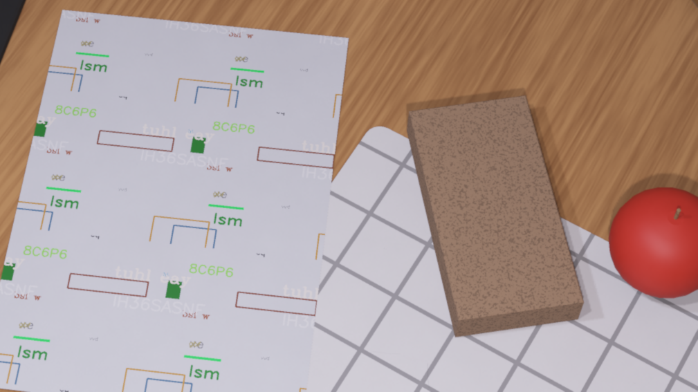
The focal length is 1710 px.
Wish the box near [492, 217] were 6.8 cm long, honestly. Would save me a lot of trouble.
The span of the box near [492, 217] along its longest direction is 16.2 cm.
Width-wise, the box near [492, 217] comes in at 8.5 cm.
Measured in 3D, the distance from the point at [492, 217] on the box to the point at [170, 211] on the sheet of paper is 21.7 cm.
